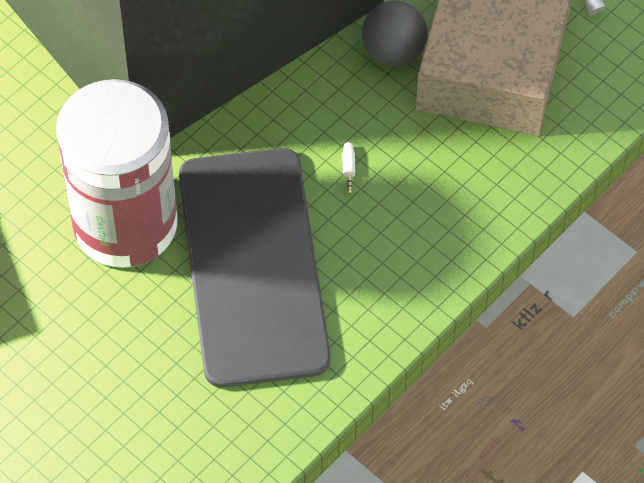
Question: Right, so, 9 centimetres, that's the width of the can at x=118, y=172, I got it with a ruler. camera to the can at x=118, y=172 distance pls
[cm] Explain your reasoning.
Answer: Actual span = 9.0 cm (given)
Edges: (64, 178), (172, 168)
Span in the image = sqrt((172 - 64)**2 + (178 - 168)**2) = 108 px
Focal length ~ 2400 px
Depth = focal length * actual span / span in the image = 2400 * 9.0 / 108 = 200.0 cm
